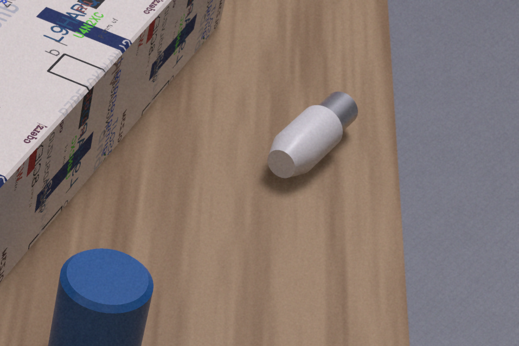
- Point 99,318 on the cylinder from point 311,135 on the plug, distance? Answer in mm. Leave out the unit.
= 112
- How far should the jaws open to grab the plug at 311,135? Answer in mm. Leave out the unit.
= 13
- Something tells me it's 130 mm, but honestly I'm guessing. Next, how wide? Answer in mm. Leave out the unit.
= 13
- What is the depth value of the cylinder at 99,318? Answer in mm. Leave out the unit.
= 398
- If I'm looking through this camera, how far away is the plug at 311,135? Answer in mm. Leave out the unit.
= 485
